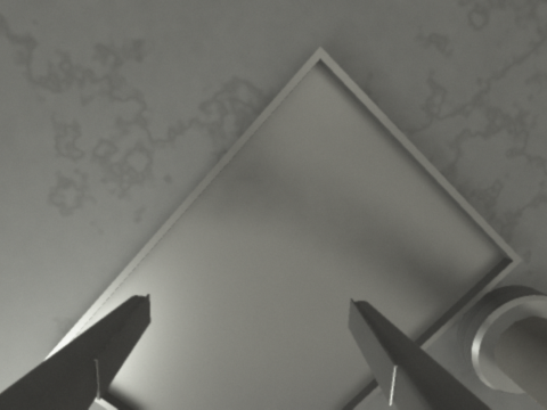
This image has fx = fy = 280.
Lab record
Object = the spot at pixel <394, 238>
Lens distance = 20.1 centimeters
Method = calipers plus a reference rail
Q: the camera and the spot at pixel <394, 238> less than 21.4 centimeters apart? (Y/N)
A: Y
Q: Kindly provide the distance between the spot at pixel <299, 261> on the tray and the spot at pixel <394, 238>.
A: 7 centimeters
